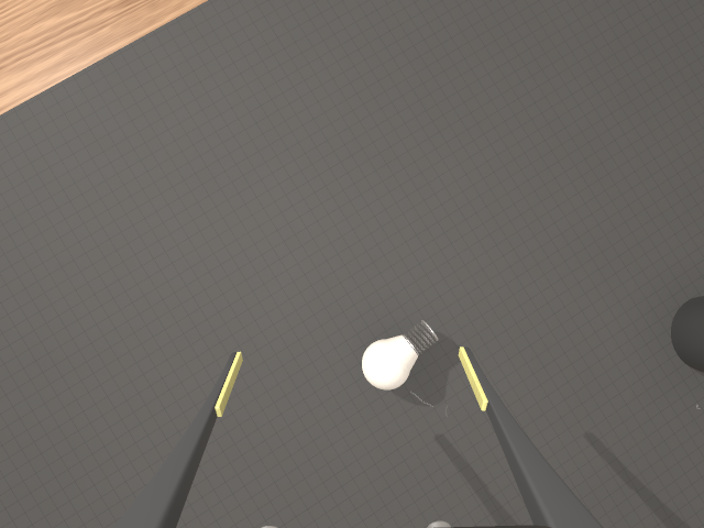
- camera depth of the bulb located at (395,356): 209mm.
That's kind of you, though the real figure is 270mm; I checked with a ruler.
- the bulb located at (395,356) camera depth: 270mm.
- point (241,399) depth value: 300mm.
